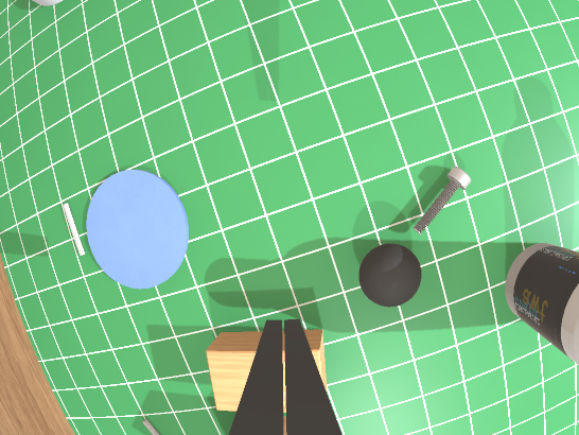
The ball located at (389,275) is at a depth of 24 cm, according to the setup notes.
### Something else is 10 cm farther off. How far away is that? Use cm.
34 cm

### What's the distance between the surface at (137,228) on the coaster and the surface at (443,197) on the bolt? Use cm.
approximately 25.2 cm

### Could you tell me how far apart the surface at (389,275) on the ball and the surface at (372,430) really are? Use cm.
approximately 16.7 cm

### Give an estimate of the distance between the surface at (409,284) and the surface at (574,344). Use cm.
approximately 11.8 cm

